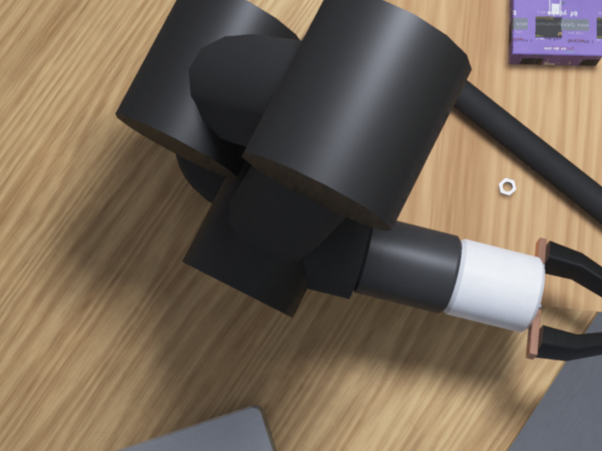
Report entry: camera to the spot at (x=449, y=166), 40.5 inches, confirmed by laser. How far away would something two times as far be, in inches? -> 81
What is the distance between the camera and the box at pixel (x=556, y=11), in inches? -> 39.6
